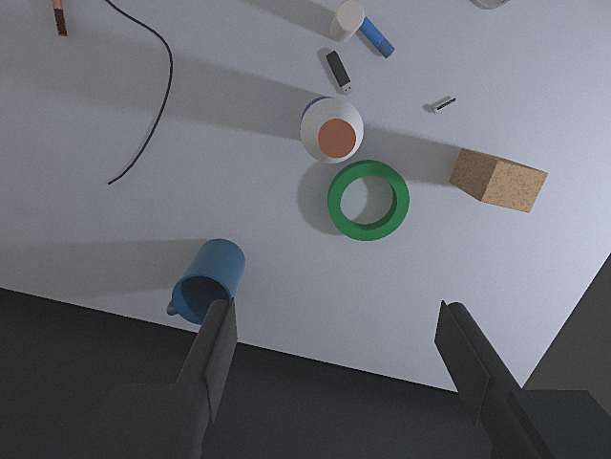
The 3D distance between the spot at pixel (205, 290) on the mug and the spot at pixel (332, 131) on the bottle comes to 32.6 centimetres.
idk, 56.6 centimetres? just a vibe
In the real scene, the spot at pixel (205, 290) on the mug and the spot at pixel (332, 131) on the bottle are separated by 32.6 centimetres, point to point.
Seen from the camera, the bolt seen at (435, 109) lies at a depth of 44.6 centimetres.
